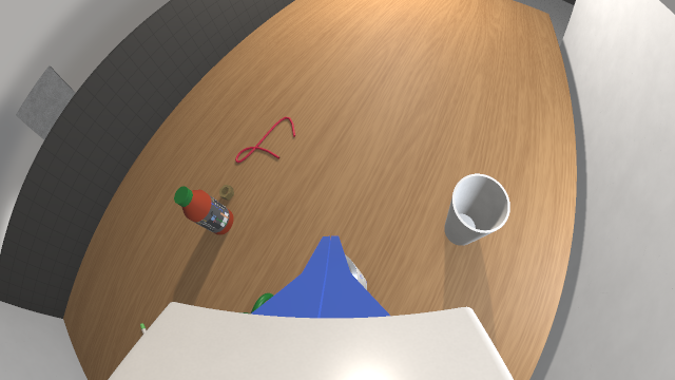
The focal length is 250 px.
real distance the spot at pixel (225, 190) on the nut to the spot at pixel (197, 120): 29 cm.
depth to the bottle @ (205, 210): 36 cm.
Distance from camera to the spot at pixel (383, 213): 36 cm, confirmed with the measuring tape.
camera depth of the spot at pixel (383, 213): 36 cm.
